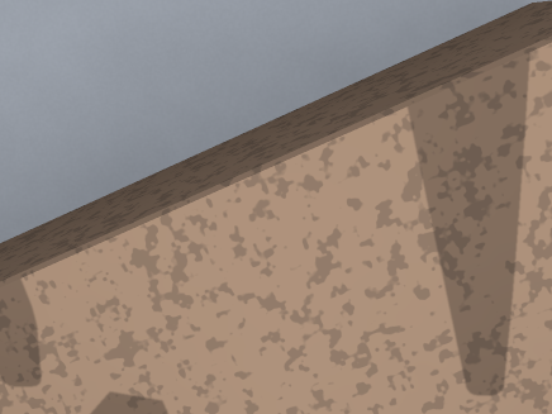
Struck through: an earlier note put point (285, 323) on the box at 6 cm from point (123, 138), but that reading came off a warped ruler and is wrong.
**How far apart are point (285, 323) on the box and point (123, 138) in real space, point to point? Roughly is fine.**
It comes to 7 cm.

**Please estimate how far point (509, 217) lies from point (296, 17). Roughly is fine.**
Looks like 7 cm.

